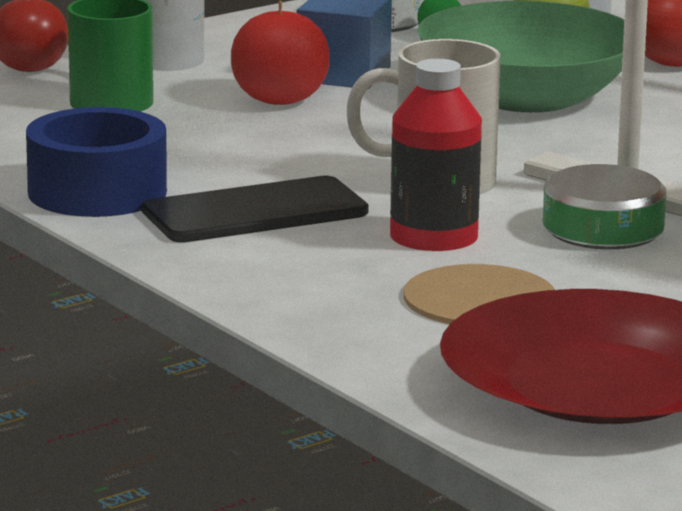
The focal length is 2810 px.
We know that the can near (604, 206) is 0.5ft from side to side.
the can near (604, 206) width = 0.5ft
